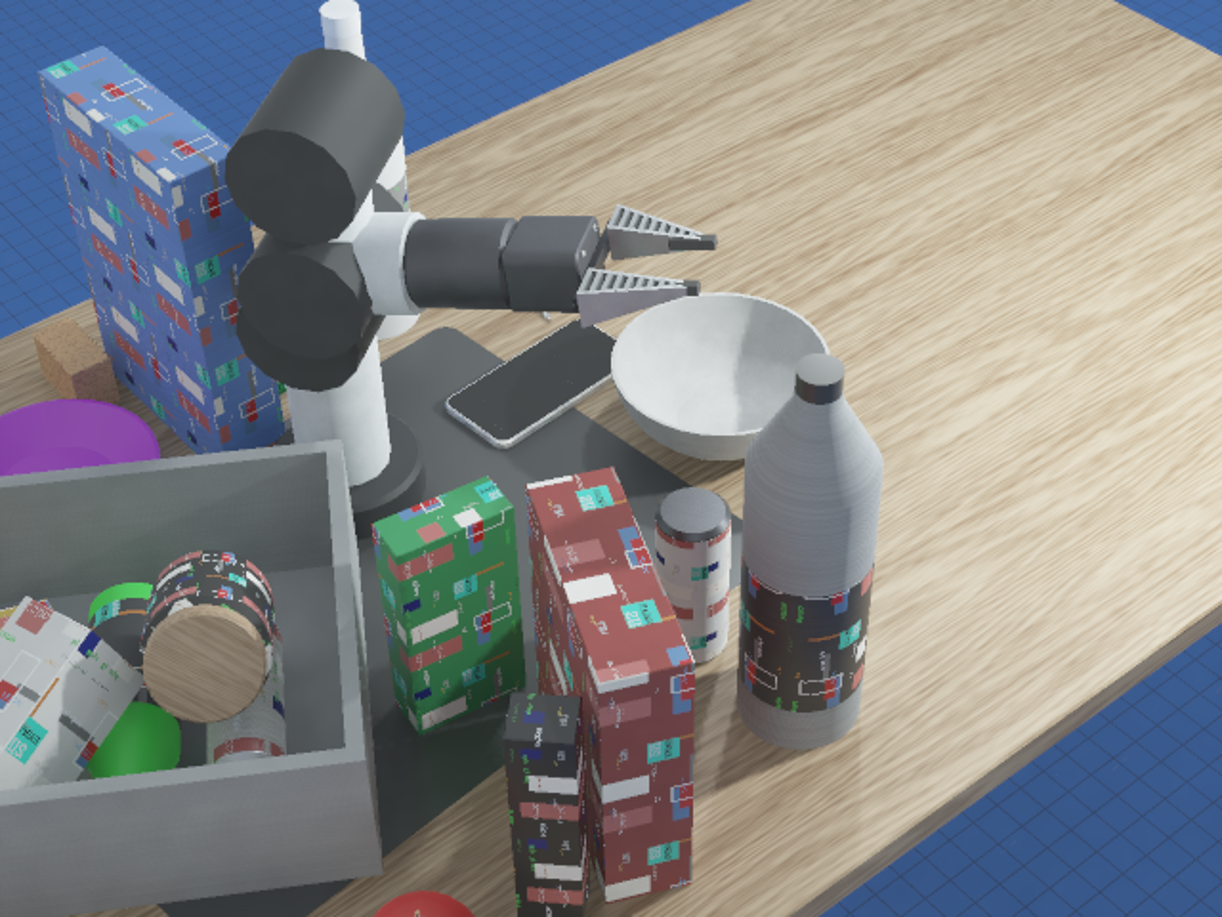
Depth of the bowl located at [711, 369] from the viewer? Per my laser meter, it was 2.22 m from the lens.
2.22 m.
